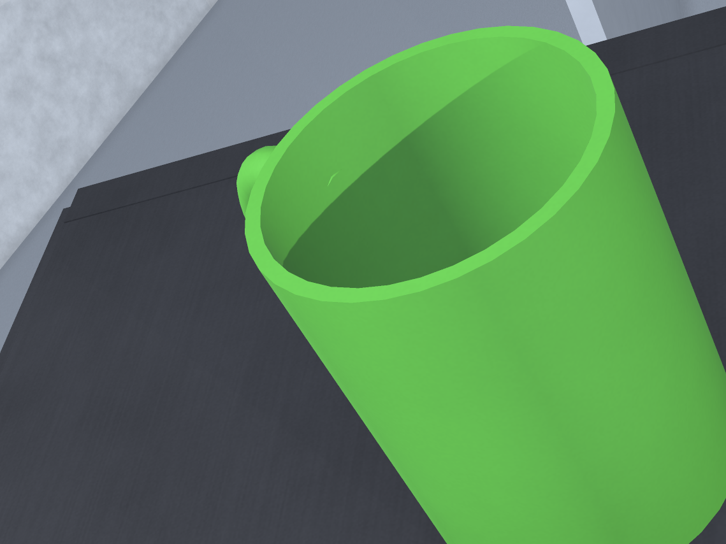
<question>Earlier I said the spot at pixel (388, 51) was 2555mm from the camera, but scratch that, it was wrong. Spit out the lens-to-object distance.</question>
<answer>approximately 3346mm</answer>
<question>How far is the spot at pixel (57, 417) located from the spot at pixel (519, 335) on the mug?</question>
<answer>approximately 189mm</answer>
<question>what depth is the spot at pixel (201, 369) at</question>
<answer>approximately 339mm</answer>
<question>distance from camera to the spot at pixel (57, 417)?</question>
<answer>approximately 351mm</answer>
